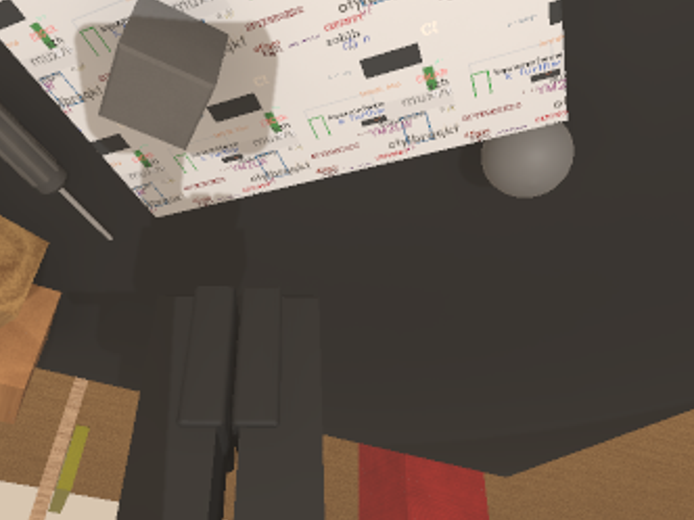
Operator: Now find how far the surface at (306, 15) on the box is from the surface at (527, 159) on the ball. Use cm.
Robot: 12.5 centimetres
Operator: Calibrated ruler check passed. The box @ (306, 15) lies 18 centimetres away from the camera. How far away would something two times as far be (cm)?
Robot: 36 centimetres
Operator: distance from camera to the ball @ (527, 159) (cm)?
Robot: 25.9 centimetres
